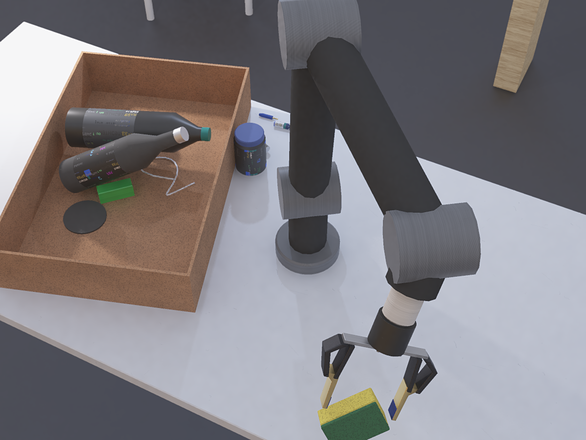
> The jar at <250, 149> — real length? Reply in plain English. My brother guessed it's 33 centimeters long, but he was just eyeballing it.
It's about 12 centimeters long.
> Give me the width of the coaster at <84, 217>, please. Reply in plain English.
Close to 9 centimeters.
